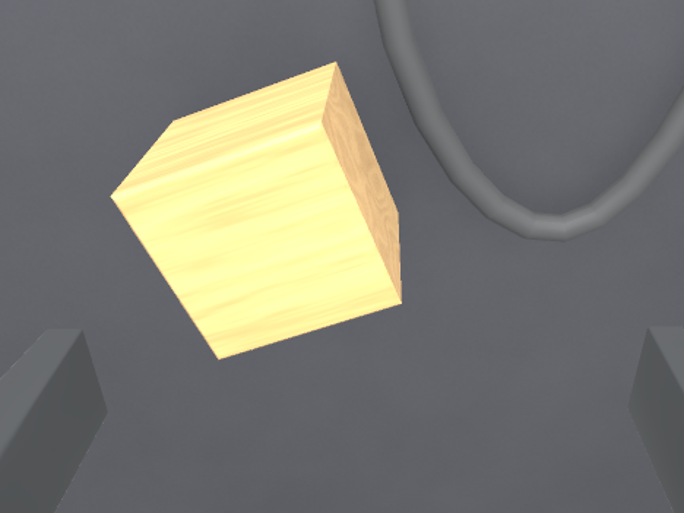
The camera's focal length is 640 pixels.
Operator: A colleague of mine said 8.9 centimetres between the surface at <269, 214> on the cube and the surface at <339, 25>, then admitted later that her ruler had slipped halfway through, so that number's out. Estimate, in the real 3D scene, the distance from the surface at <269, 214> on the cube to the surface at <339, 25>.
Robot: approx 4.6 centimetres
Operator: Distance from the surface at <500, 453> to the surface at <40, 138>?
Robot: Roughly 15 centimetres in a straight line.
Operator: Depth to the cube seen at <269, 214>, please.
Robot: That's 11.1 centimetres.
